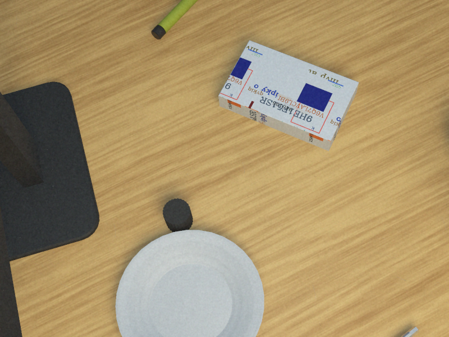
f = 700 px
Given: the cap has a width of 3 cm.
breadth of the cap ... 3 cm.
